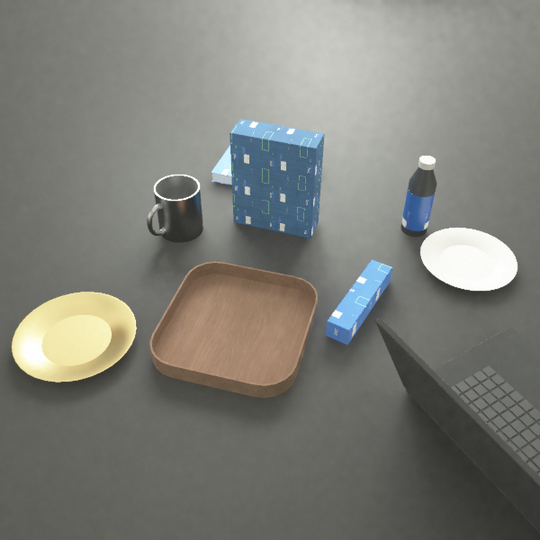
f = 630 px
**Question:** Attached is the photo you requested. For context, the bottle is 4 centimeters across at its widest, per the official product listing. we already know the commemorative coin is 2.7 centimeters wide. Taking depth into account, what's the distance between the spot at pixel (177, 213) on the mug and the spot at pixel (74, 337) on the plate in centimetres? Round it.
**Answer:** around 23 centimeters

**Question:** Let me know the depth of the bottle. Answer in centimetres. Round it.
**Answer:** around 94 centimeters

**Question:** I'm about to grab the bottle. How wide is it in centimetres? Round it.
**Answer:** 4 centimeters

